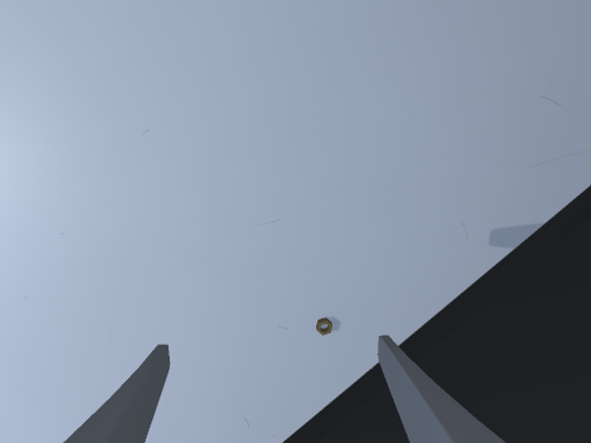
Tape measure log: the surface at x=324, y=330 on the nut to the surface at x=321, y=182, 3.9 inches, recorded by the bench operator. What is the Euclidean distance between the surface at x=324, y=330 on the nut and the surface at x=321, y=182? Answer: 3.9 inches
